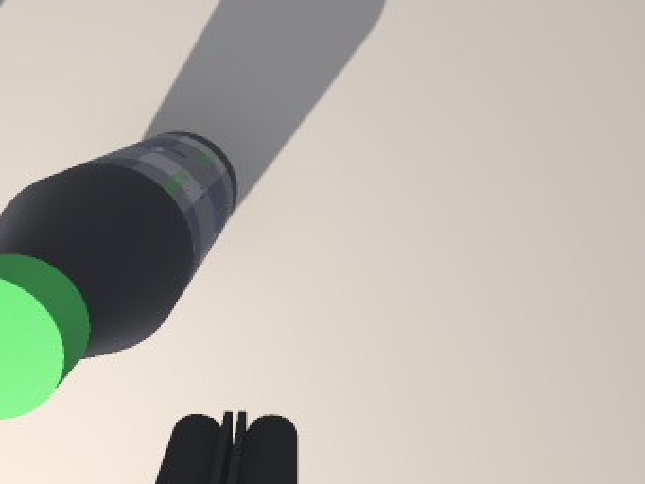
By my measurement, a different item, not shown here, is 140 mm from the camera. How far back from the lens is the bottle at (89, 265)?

132 mm

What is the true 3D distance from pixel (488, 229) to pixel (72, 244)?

196 mm

